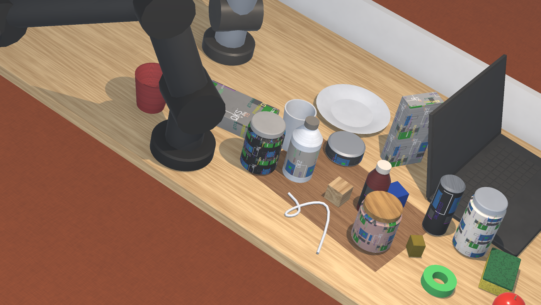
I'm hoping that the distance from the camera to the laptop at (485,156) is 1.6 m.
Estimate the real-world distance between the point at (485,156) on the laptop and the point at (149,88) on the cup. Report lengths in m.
0.78 m
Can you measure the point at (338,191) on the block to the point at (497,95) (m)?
0.49 m
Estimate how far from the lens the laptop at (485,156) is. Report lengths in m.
2.42 m
